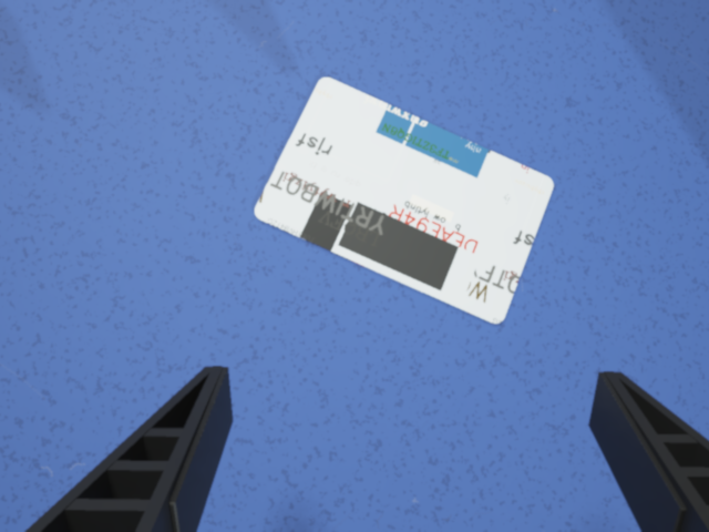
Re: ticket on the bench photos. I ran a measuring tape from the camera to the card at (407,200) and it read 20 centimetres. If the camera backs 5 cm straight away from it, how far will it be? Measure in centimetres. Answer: 25 cm.
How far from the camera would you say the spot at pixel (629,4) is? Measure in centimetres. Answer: 22.4 cm.
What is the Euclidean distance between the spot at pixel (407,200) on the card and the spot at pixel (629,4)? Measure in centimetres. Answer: 11.5 cm.
